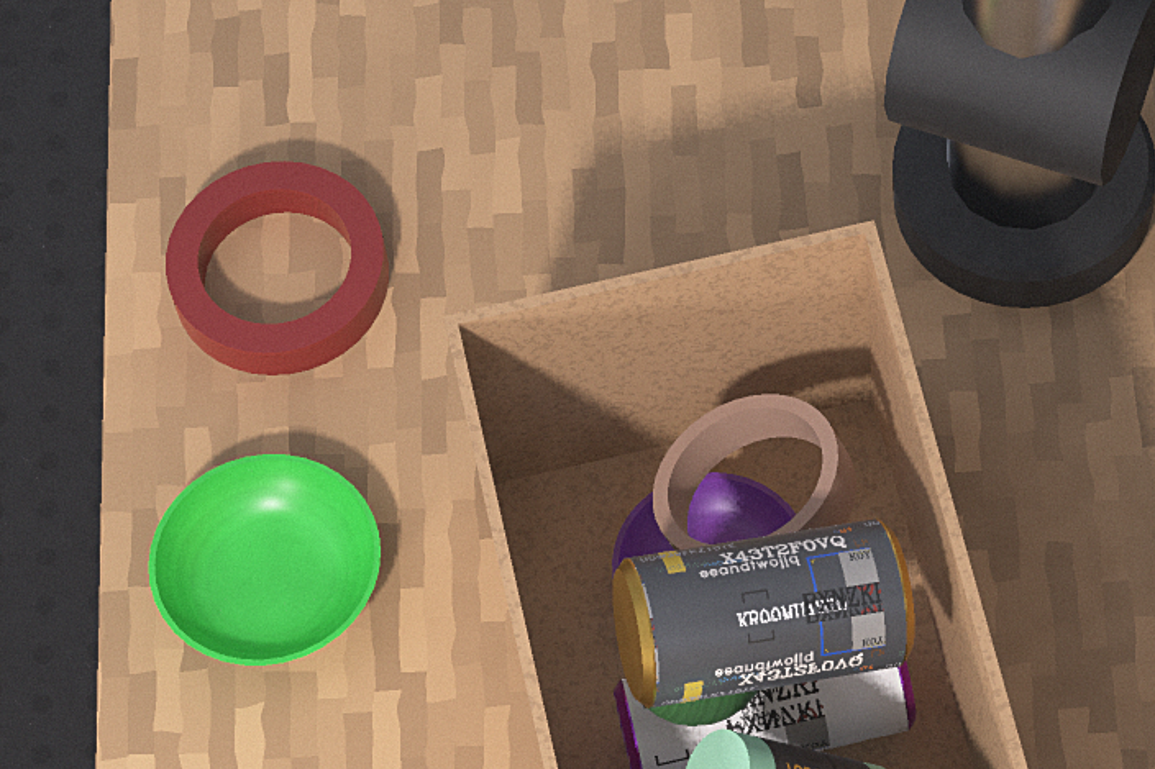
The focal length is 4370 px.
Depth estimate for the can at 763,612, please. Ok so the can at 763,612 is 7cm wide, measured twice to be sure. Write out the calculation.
Physical span = 7.0 cm (your figure)
Opposite edges: (751, 537), (775, 686)
Apparent span = sqrt((775 - 751)**2 + (686 - 537)**2) = 151 px
Depth = focal length * physical span / apparent span = 4370 * 7.0 / 151 = 202.6 cm
